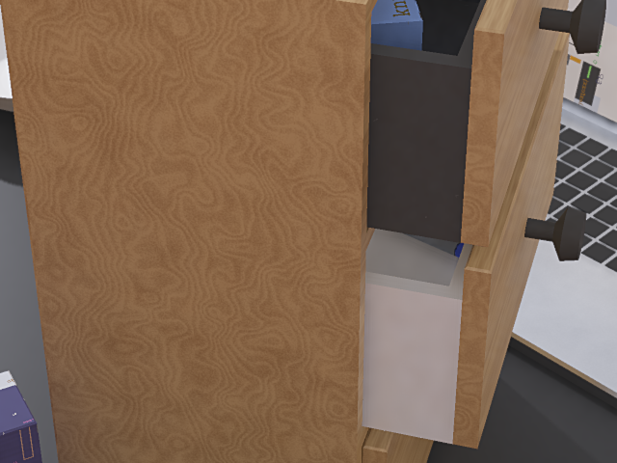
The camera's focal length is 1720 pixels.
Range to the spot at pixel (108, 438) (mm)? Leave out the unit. 859
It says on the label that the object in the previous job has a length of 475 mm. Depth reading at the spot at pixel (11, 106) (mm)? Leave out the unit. 1233
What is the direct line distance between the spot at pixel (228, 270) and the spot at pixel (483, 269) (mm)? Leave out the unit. 114
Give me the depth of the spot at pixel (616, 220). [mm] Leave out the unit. 1150
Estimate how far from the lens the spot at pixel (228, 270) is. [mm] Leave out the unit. 770
